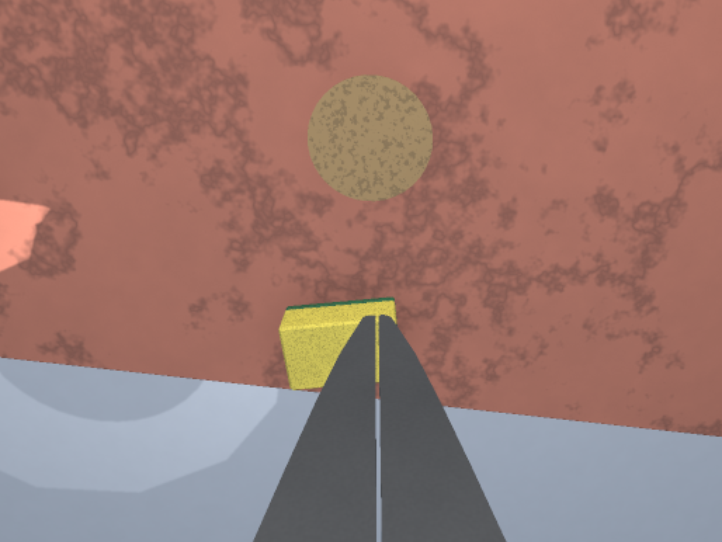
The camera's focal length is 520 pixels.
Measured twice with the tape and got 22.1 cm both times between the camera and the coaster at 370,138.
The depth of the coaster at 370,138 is 22.1 cm.
